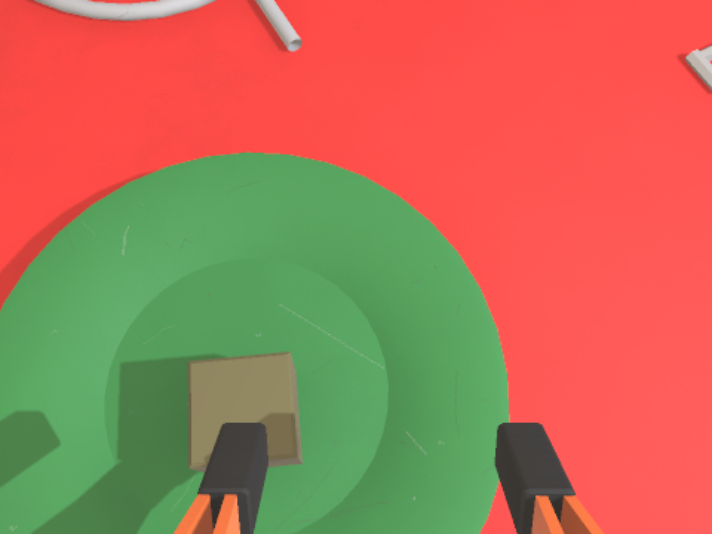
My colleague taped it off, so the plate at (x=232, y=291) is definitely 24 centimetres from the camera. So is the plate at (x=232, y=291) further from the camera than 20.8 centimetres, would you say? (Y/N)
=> Y.
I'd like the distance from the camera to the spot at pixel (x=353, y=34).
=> Approx. 29.4 centimetres.
